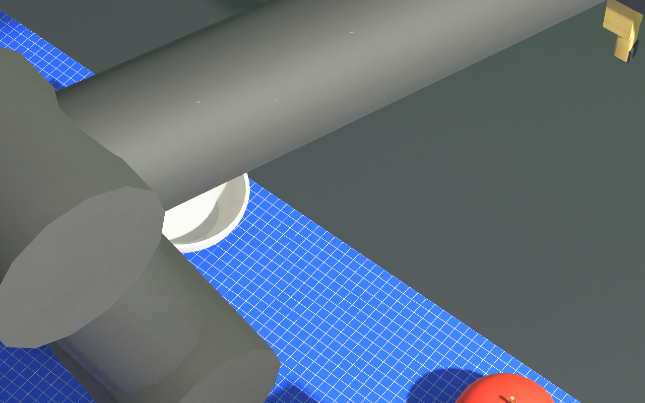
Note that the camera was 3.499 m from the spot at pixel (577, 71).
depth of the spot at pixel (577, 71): 3.499 m
